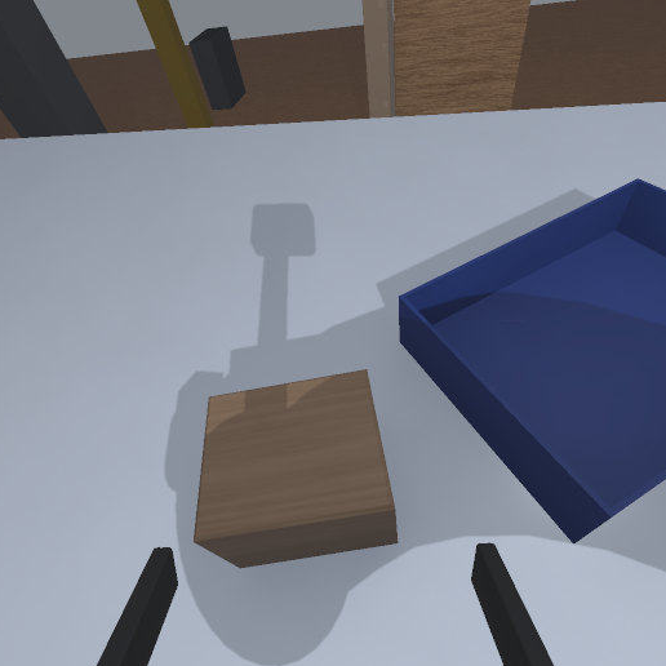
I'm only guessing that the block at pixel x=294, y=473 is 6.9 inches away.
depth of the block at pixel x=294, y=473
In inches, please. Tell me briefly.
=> Maybe 5.3 inches.
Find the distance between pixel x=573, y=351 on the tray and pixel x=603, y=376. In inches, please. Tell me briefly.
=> Looks like 0.7 inches.
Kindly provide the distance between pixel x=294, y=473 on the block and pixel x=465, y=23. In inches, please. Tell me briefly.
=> I get 81.4 inches.
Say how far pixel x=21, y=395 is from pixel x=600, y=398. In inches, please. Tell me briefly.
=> roughly 12.6 inches
